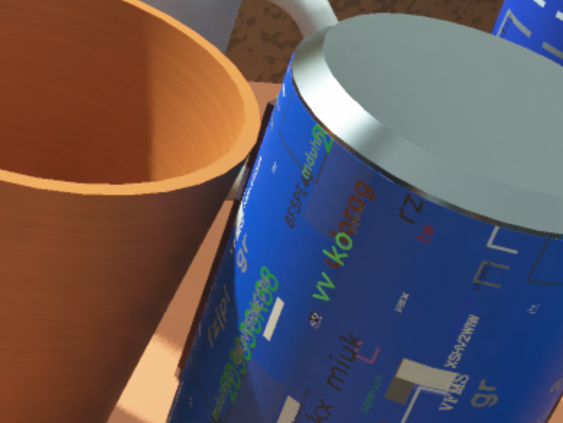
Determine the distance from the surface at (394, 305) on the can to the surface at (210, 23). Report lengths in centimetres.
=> ~15.2 cm.
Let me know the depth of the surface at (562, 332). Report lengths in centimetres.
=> ~20.1 cm.
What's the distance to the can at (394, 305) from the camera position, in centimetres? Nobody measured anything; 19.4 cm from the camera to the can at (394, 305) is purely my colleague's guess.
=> ~19.3 cm.
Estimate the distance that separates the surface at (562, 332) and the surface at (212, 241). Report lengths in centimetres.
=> ~18.6 cm.
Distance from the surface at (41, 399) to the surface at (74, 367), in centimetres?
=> ~1 cm.
